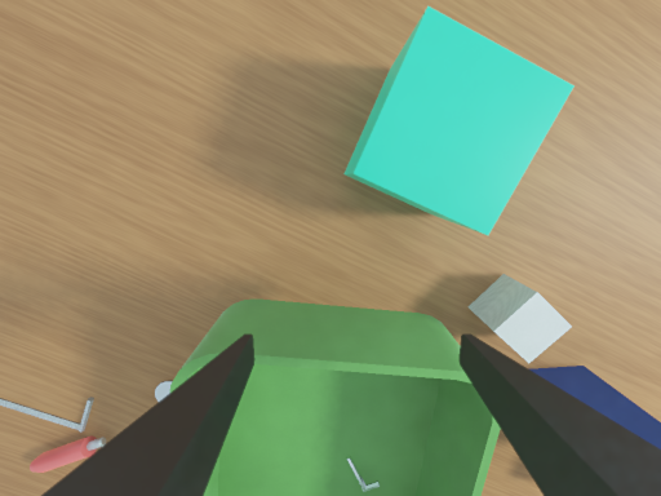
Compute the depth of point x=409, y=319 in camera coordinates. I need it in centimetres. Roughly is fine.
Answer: about 18 cm
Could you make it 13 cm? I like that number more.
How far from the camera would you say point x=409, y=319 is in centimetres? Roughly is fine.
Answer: about 18 cm
